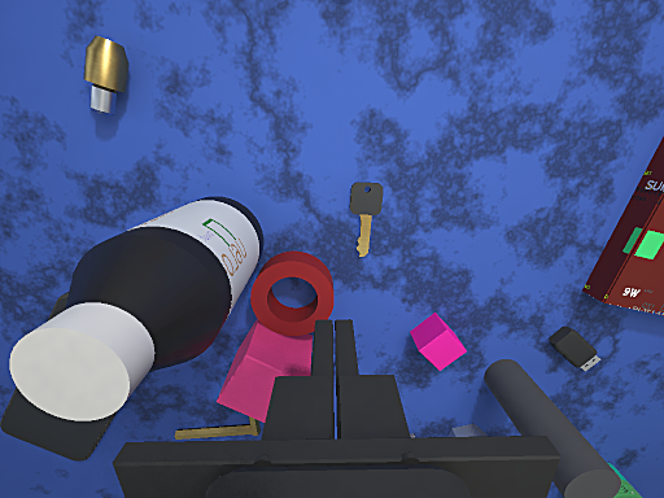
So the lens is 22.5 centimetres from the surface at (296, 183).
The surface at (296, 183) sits 22.5 centimetres from the camera.
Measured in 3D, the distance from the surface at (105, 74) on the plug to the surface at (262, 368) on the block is 20.3 centimetres.
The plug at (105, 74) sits 18.3 centimetres from the camera.
